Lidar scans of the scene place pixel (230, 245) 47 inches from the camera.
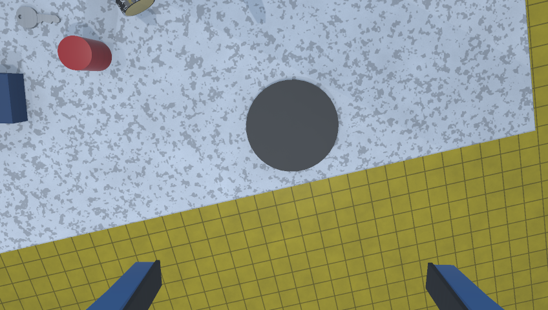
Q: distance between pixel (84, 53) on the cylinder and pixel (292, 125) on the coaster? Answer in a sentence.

A string stretched from pixel (84, 53) on the cylinder to pixel (292, 125) on the coaster would measure 8.6 inches.

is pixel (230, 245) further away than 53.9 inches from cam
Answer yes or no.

No

